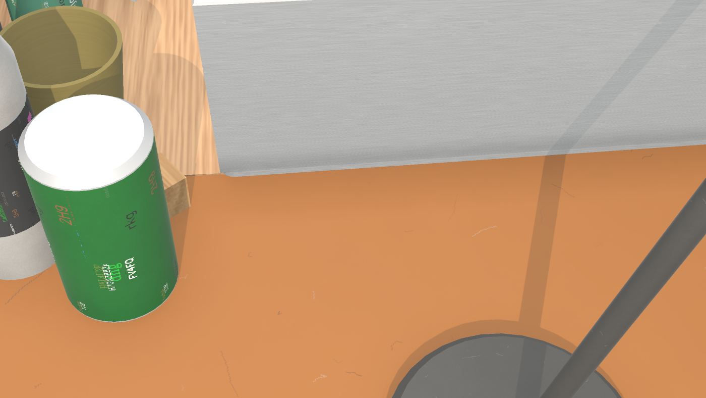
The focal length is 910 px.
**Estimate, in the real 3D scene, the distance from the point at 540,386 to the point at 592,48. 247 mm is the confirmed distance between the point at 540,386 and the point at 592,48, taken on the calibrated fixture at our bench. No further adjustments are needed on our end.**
247 mm

